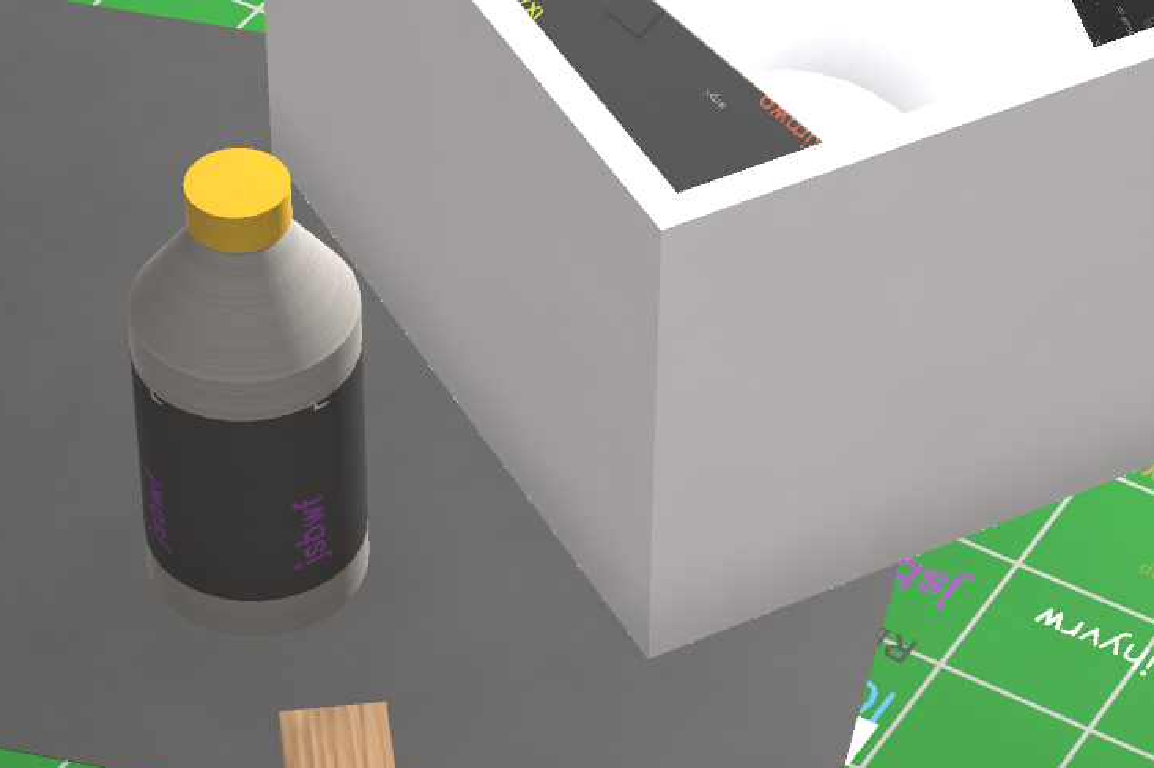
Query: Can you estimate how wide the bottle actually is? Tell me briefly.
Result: The span of the bottle from edge to edge is 0.07m.
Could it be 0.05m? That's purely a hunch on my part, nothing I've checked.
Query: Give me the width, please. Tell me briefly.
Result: For the bottle, the width is 0.07m.
